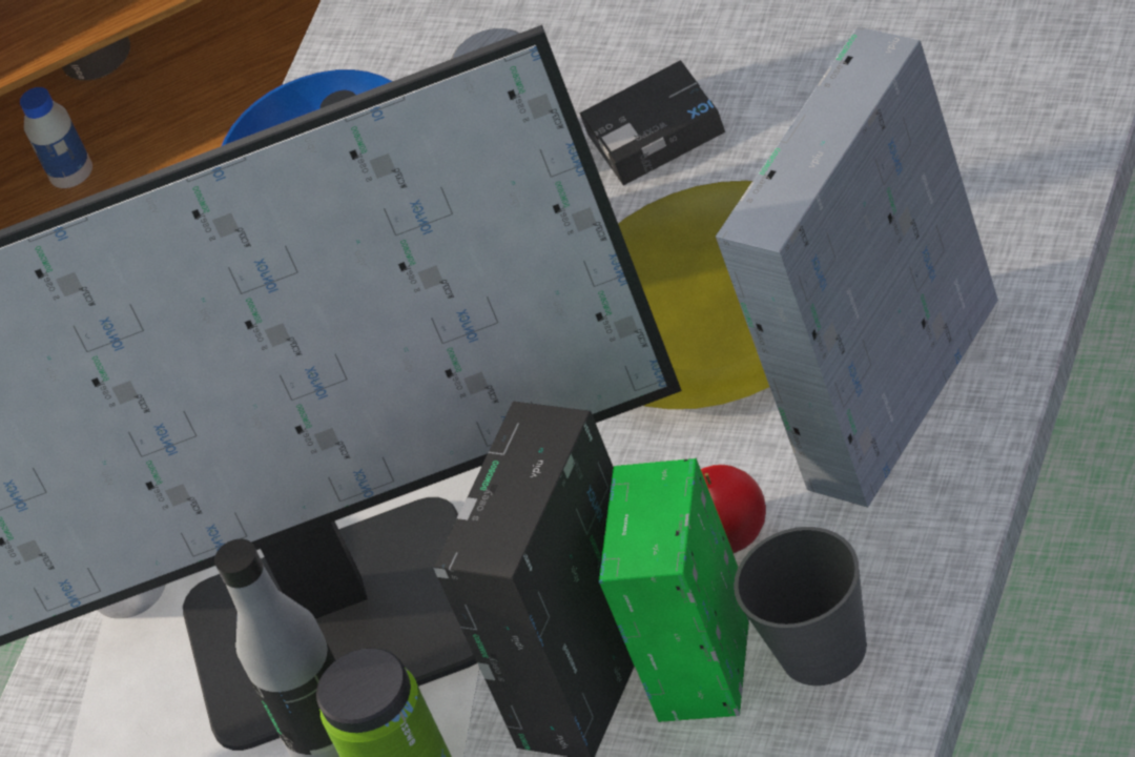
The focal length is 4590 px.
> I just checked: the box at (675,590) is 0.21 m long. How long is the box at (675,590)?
0.21 m.
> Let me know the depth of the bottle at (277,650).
That's 3.52 m.
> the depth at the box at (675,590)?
It's 3.45 m away.
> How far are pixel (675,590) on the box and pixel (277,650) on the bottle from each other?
Straight line: 0.31 m.
